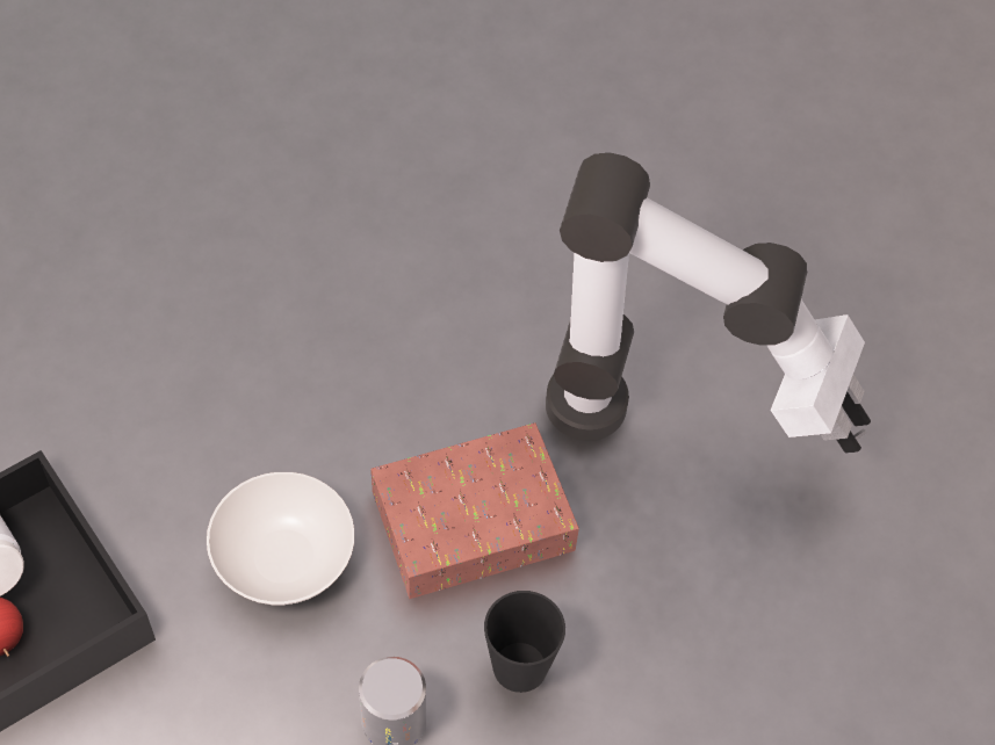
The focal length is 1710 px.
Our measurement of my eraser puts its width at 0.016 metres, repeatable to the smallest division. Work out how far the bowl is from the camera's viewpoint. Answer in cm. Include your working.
True size: about 17.4 cm
Endpoints: (207, 538), (353, 538)
Size in the image = 353 - 207 = 146 px
Distance = focal length * true size / size in the image = 1710 * 17.4 / 146 = 203.8 cm
